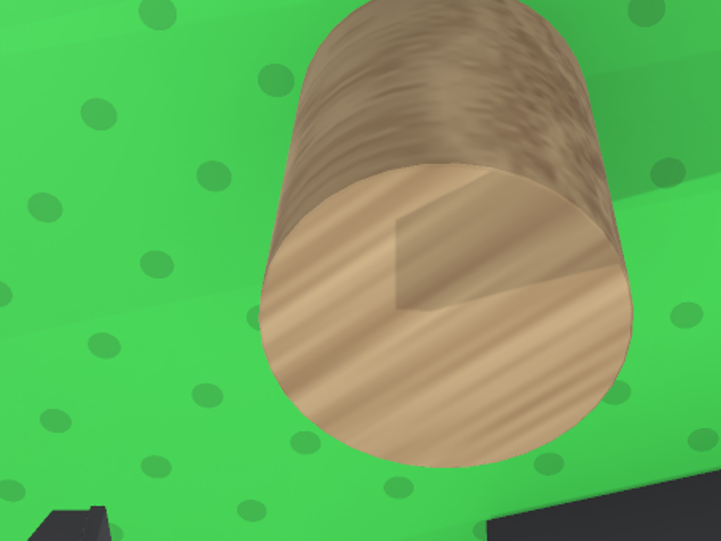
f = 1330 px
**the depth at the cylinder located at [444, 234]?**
15.7 centimetres

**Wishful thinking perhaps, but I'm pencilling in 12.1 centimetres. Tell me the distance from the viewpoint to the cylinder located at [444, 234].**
15.7 centimetres

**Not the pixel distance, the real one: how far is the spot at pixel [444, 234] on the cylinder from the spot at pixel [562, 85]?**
3.9 centimetres

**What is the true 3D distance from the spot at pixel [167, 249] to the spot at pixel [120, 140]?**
2.1 centimetres

